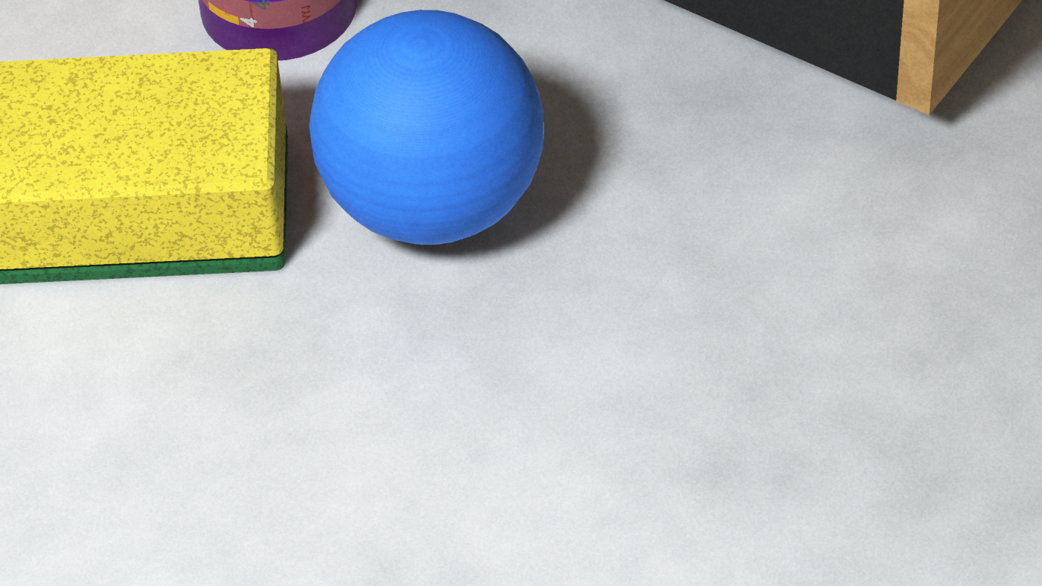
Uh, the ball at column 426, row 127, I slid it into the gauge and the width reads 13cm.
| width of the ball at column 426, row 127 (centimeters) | 13 |
